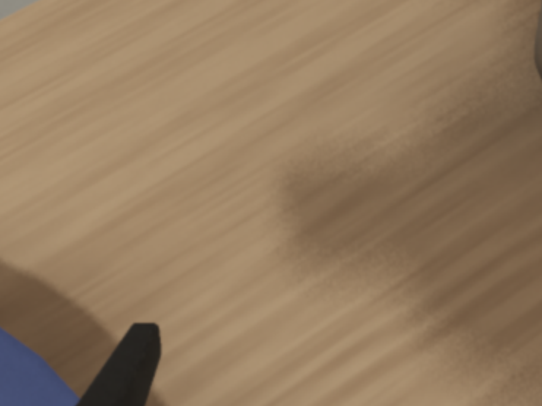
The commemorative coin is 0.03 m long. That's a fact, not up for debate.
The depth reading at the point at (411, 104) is 0.31 m.
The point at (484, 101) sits 0.31 m from the camera.
